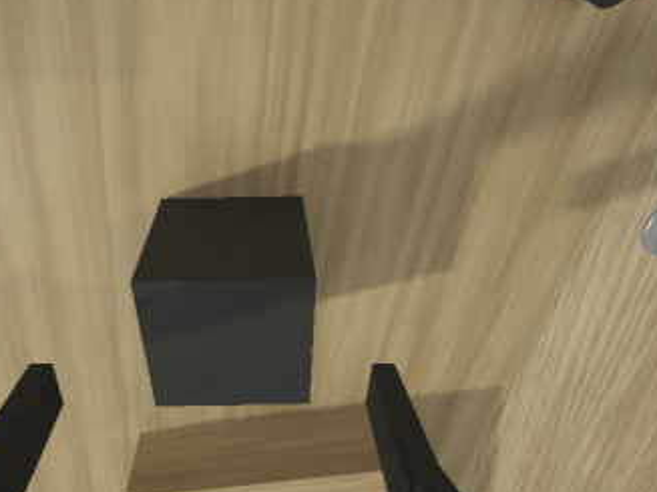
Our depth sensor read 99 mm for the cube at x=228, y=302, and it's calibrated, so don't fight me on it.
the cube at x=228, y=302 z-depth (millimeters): 99
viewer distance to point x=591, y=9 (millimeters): 115
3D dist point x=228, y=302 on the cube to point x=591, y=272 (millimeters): 114
